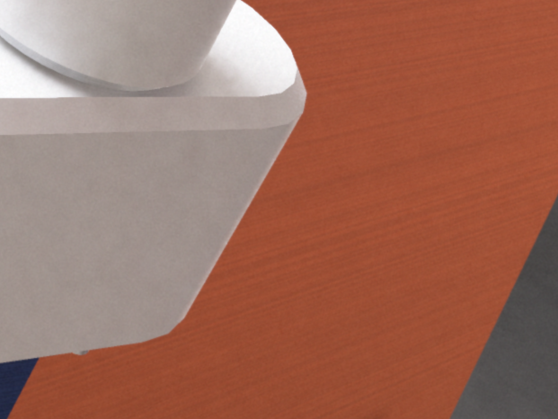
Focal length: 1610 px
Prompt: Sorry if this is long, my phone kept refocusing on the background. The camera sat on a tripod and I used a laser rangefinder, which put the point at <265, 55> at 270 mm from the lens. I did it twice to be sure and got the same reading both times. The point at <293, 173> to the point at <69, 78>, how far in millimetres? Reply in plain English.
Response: It comes to 343 mm.

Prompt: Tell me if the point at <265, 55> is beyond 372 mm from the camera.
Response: No

